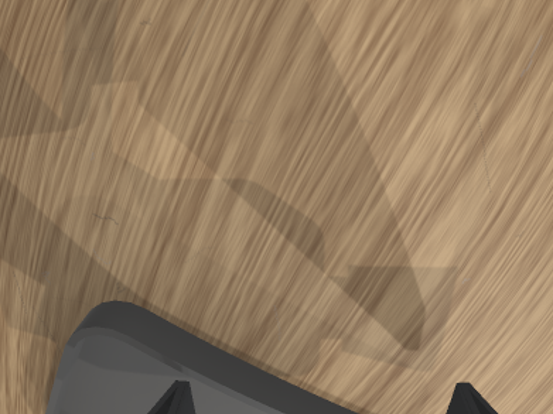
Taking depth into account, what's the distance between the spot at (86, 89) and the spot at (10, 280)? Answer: roughly 9 centimeters
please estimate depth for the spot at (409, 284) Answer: roughly 13 centimeters
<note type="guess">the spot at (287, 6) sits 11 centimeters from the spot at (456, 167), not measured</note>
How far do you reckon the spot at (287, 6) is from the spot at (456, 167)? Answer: roughly 7 centimeters
